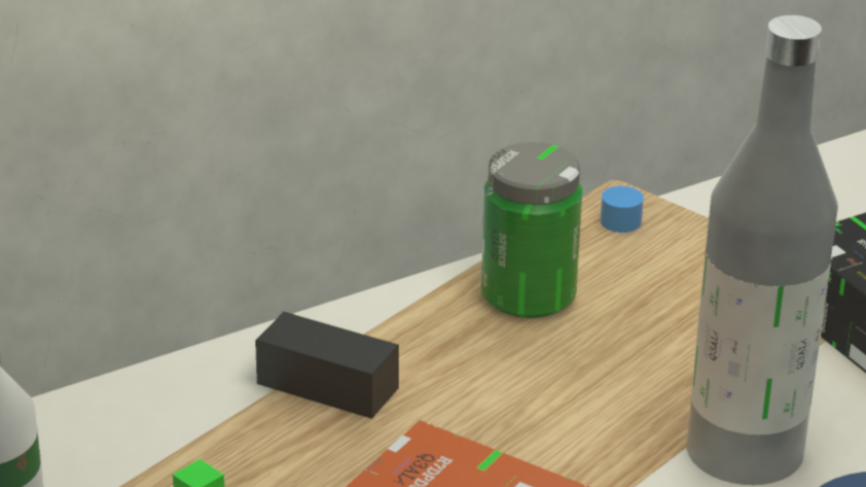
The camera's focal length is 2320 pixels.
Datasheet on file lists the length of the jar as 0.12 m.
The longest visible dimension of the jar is 0.12 m.
